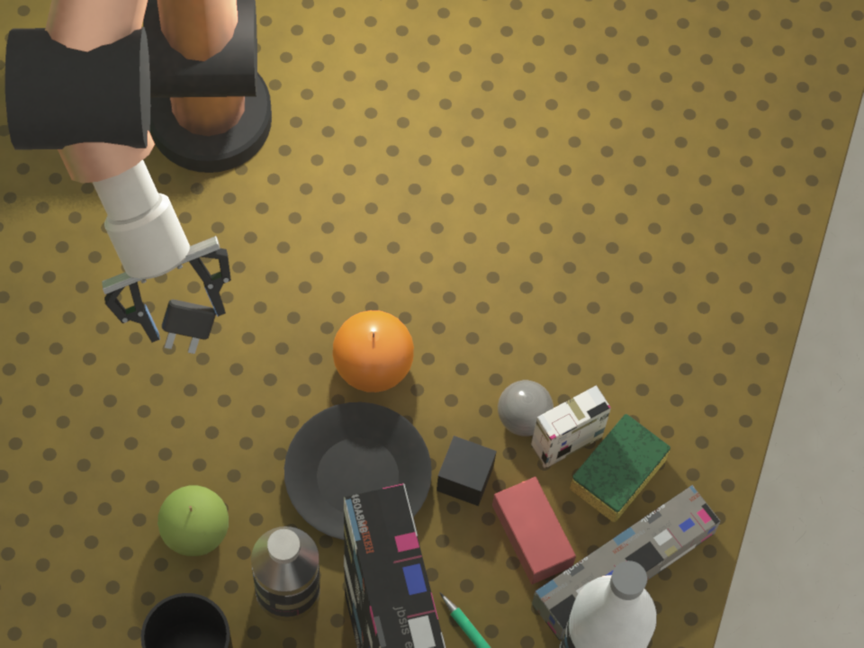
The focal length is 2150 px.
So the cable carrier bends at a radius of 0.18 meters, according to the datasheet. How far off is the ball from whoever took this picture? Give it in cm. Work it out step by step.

Physical span ~ 4.2 cm
Edges: (504, 392), (537, 417)
Span in the image = sqrt((537 - 504)**2 + (417 - 392)**2) = 41 px
Depth = focal length * physical span / span in the image = 2150 * 4.2 / 41 = 220.2 cm
